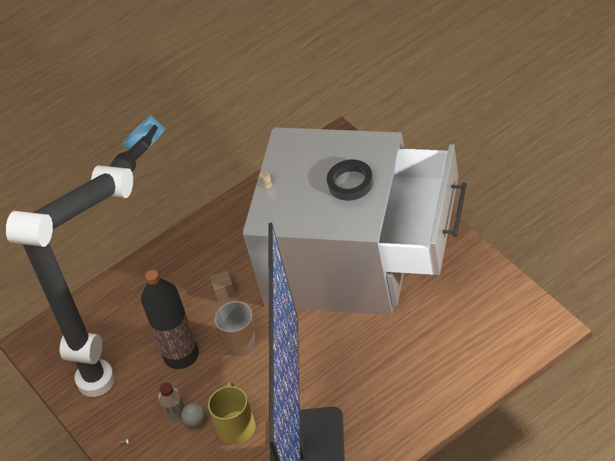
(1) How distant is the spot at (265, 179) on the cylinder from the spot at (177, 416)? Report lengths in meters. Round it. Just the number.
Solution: 0.6
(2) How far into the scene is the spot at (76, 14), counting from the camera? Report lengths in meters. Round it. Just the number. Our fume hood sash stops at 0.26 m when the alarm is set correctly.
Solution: 6.1
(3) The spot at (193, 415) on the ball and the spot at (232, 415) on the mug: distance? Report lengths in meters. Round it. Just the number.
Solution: 0.1
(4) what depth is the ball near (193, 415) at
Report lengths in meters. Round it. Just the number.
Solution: 3.8
